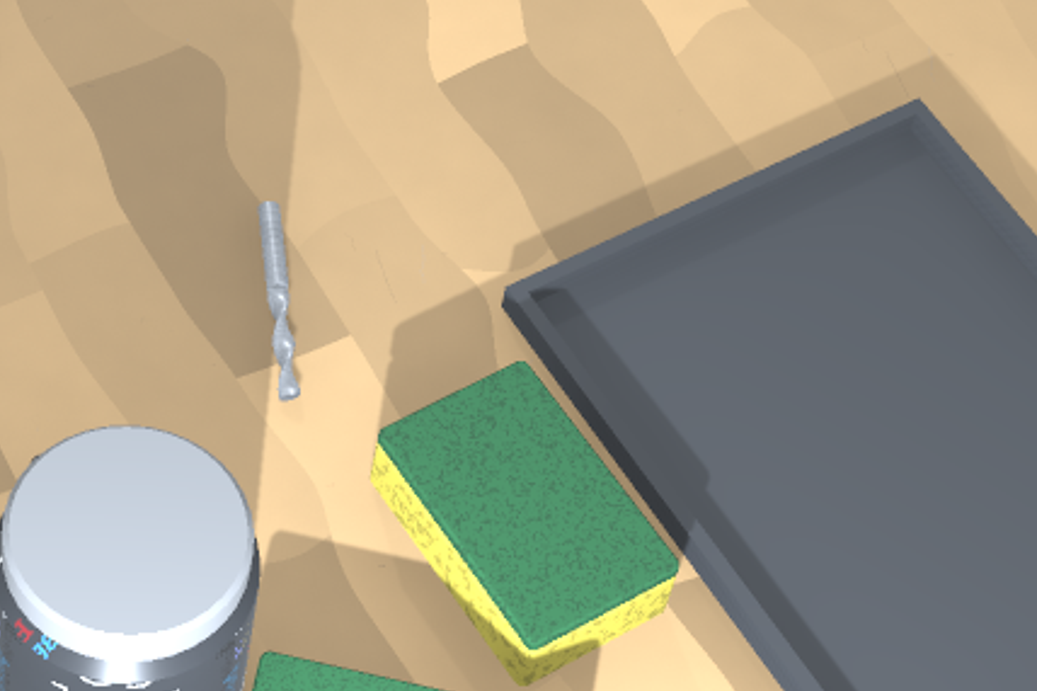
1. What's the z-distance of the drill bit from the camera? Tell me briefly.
The drill bit sits about 1229 mm away.
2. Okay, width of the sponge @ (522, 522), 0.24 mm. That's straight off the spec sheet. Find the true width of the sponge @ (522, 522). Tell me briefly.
I think there's been a mix-up: it looks like 68 mm, not 0.24 mm.
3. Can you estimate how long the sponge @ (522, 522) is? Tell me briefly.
Estimated 102 mm.
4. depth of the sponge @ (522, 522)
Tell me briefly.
That's 1149 mm.
